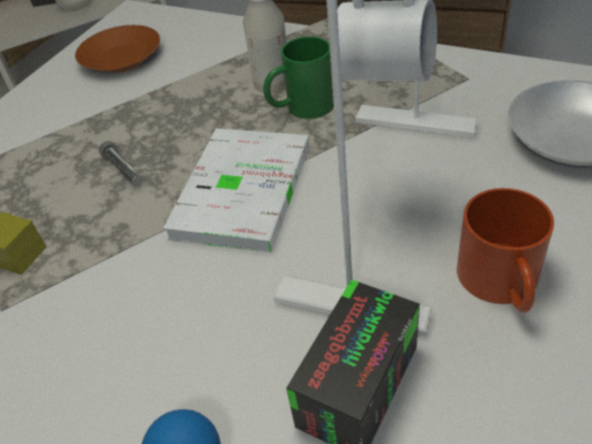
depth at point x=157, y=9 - 116.3 centimeters
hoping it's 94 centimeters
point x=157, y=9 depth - 116.3 centimeters
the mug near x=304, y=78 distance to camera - 82.8 centimeters
